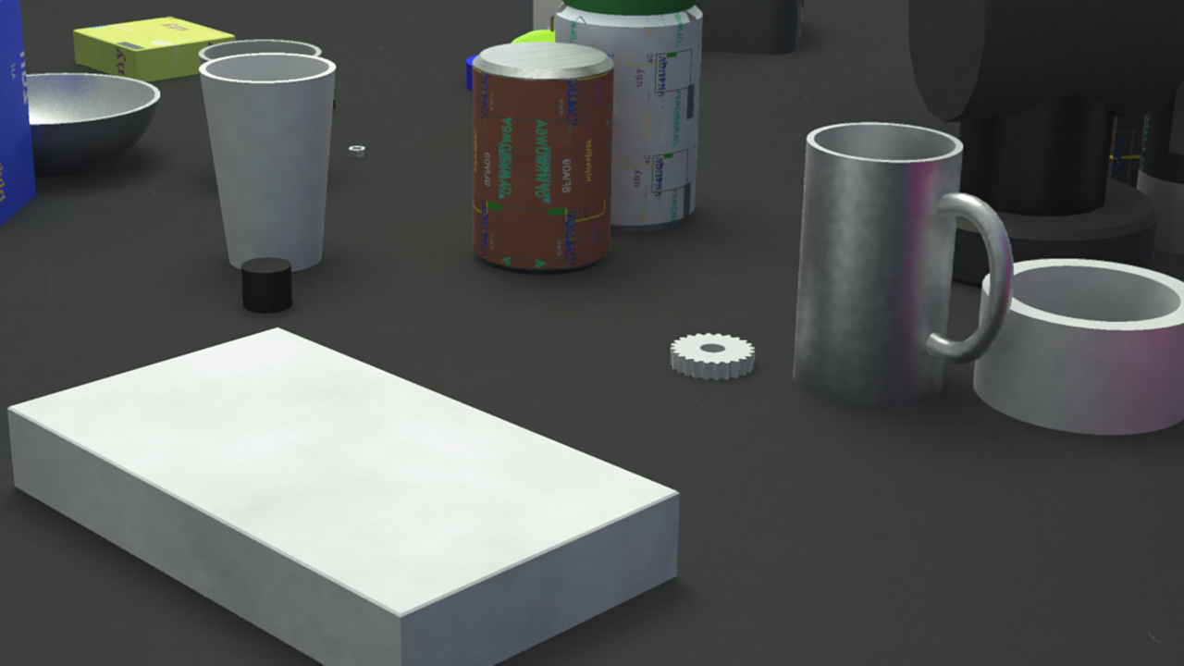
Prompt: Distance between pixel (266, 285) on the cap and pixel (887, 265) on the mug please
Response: 0.31 m.

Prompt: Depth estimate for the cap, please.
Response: 0.951 m.

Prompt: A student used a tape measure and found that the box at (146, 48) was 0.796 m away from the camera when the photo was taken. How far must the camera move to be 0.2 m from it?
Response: 0.596 m.

